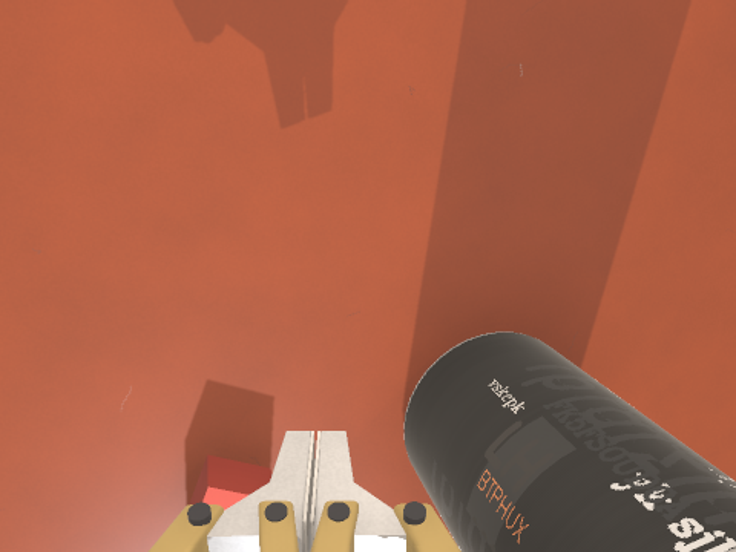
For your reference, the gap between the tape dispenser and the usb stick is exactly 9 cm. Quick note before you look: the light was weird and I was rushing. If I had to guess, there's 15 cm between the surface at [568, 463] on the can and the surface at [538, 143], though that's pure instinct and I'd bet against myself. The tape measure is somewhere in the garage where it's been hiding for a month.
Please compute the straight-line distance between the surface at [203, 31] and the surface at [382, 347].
About 11.2 cm

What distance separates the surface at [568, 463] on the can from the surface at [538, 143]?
About 10.8 cm

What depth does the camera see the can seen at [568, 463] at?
About 15.2 cm

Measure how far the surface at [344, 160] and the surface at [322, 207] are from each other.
About 1.6 cm

